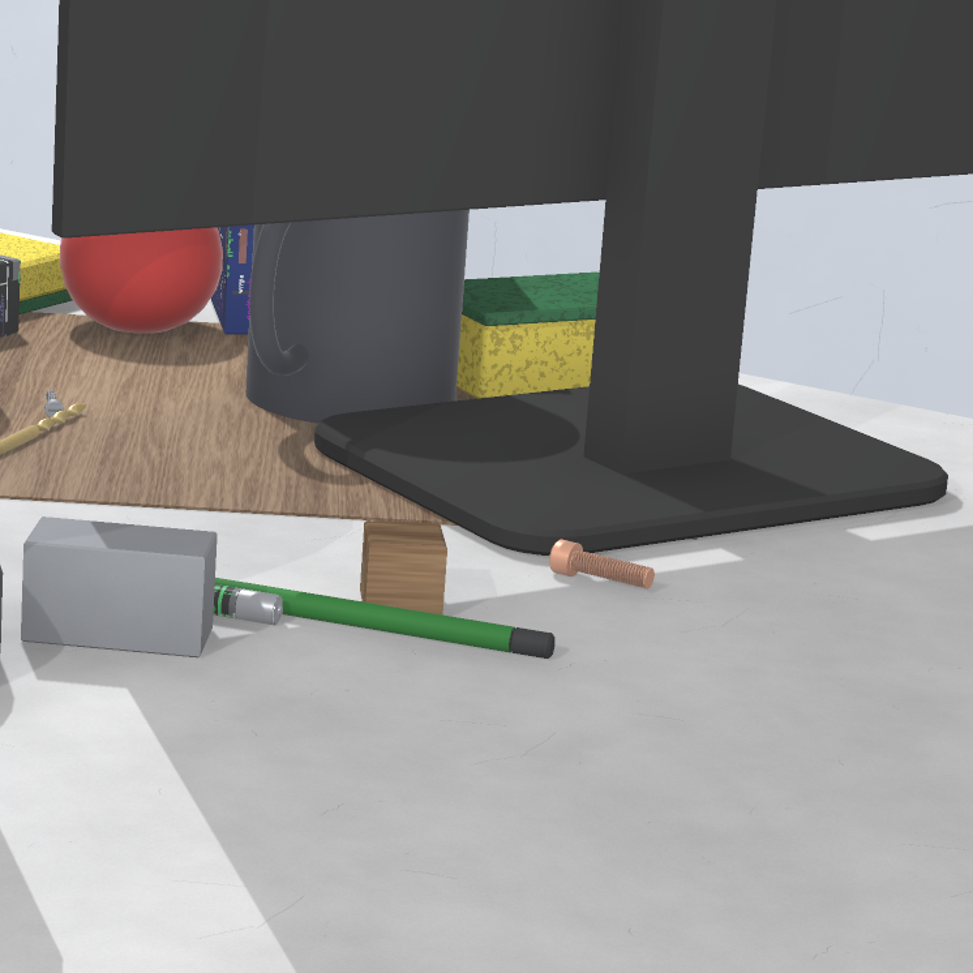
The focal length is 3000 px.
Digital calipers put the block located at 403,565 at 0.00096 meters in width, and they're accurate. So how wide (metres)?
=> Roughly 0.029 meters. The 0.00096 meters figure must have the wrong number or unit.
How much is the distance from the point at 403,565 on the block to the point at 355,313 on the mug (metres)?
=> 0.238 meters
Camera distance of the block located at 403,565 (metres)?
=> 1.032 meters
